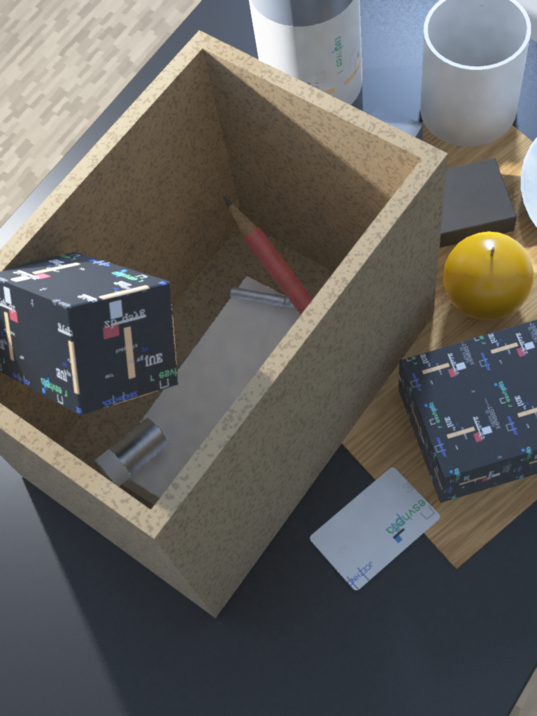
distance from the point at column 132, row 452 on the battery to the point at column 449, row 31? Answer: About 0.461 m
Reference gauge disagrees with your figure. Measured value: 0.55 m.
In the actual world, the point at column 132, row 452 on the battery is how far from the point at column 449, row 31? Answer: 0.55 m
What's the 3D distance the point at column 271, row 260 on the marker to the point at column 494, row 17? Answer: About 0.364 m
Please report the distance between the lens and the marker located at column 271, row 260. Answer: About 0.92 m
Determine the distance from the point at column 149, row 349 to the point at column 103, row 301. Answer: About 0.053 m
